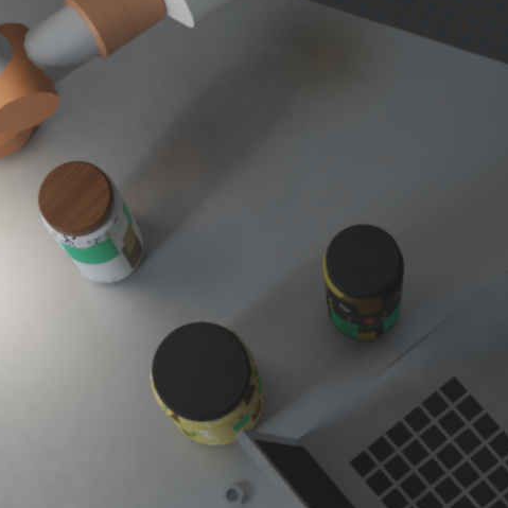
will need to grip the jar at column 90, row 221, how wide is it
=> 6.1 cm.
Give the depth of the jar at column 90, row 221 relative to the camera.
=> 108.8 cm.
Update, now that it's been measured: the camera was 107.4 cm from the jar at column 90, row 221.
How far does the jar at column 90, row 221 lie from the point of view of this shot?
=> 107.4 cm.
